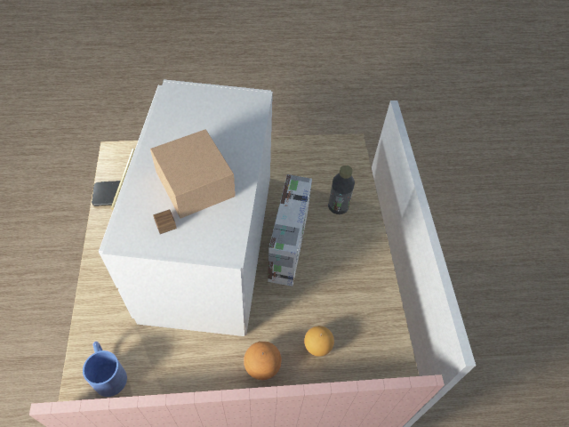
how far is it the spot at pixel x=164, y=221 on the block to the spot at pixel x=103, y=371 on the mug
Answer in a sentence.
As the crow flies, the spot at pixel x=164, y=221 on the block to the spot at pixel x=103, y=371 on the mug is 393 millimeters.

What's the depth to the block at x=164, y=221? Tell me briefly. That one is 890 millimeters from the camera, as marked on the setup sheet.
The camera depth at the block at x=164, y=221 is 890 millimeters.

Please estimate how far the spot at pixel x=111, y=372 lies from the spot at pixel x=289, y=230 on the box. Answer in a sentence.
The distance from the spot at pixel x=289, y=230 on the box to the spot at pixel x=111, y=372 is 473 millimeters.

